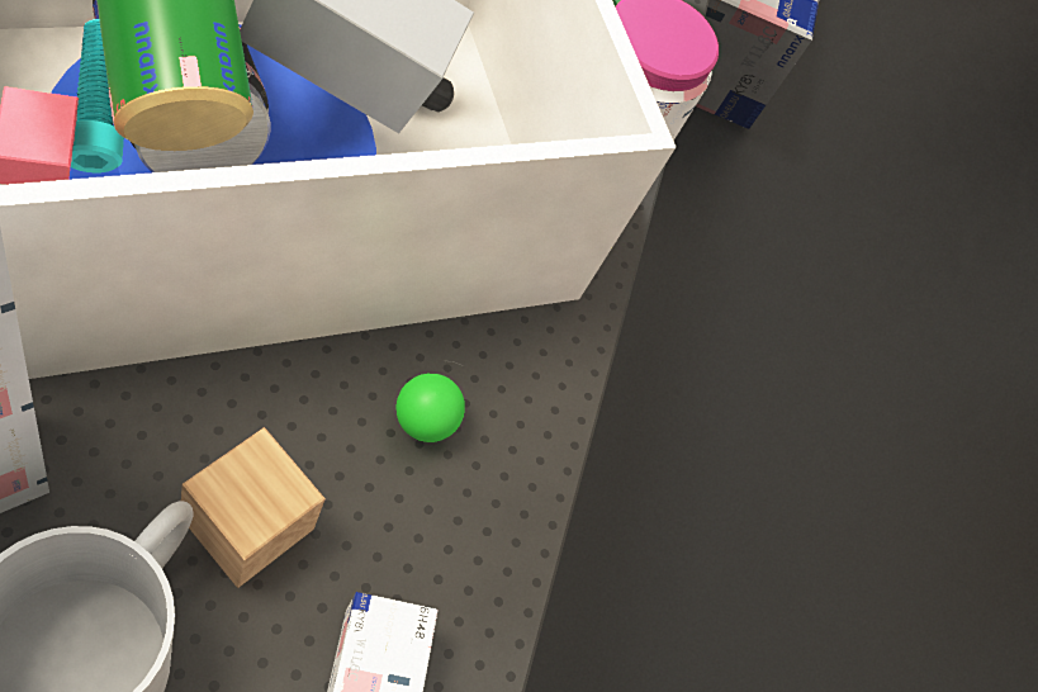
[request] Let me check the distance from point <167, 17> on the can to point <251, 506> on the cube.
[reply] 24 cm
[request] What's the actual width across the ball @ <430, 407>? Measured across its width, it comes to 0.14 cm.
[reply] It looks closer to 4 cm, so I'd double-check that 0.14 cm.
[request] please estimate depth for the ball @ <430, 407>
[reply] 64 cm
